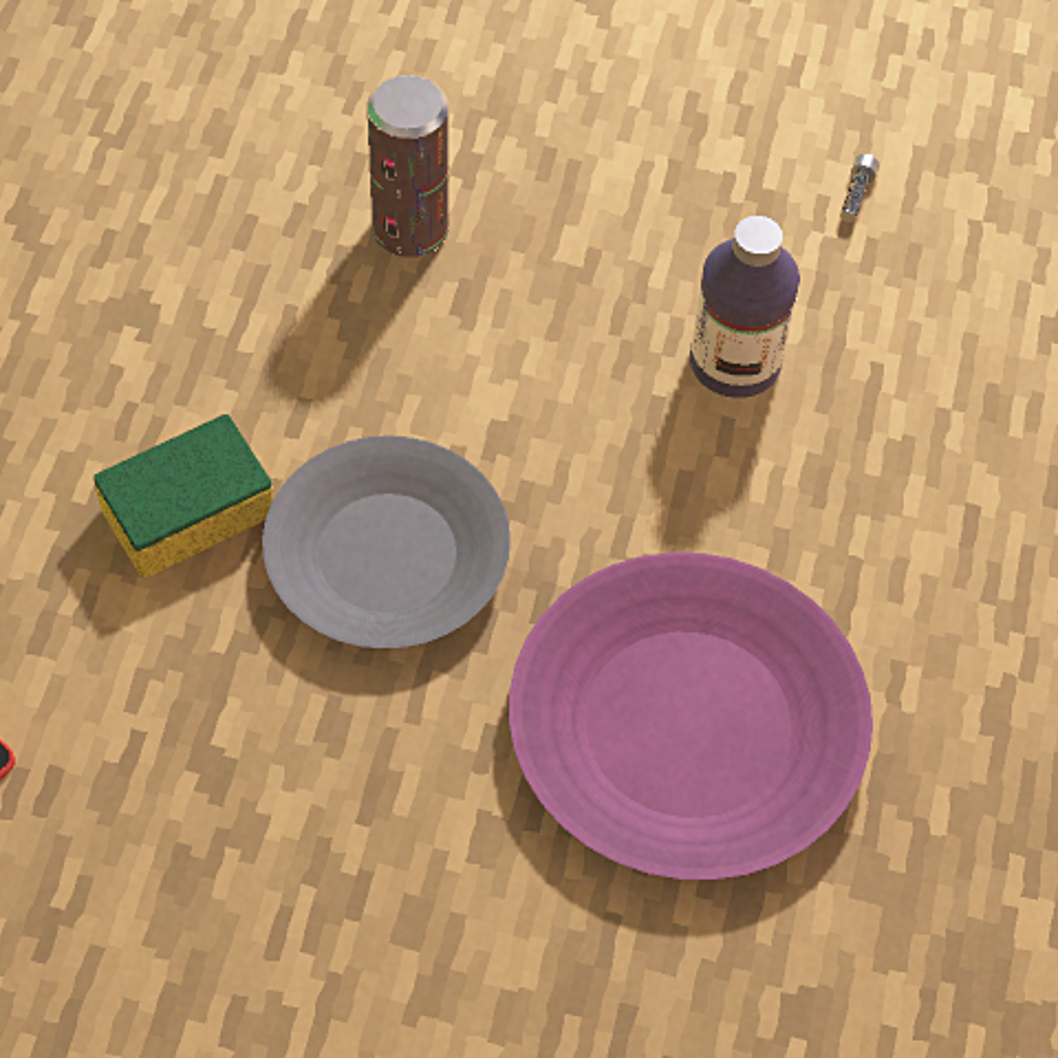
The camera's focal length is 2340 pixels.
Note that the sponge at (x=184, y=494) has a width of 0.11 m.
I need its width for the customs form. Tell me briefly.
The width of the sponge at (x=184, y=494) is 0.11 m.
